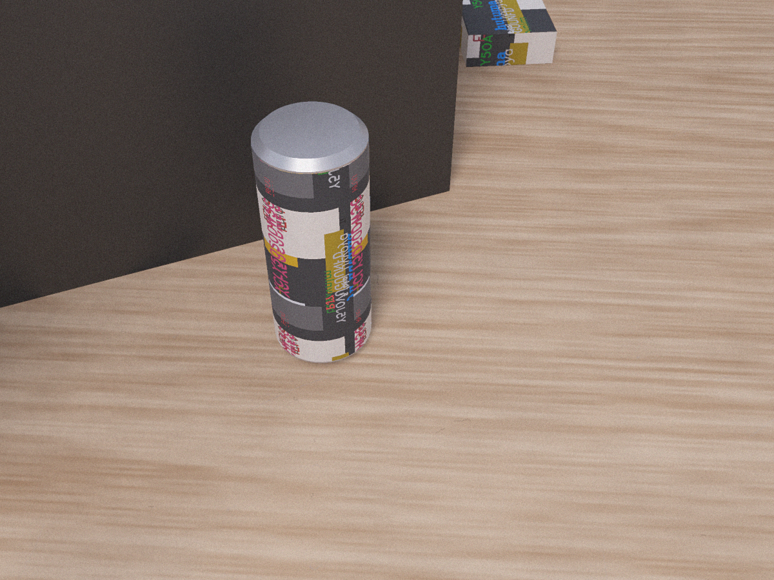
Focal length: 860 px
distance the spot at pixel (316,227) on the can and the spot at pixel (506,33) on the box 344 mm
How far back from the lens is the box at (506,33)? 662 mm
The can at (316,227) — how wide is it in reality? 51 mm
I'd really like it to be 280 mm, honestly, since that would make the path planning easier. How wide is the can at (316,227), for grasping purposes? 51 mm
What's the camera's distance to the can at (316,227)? 390 mm
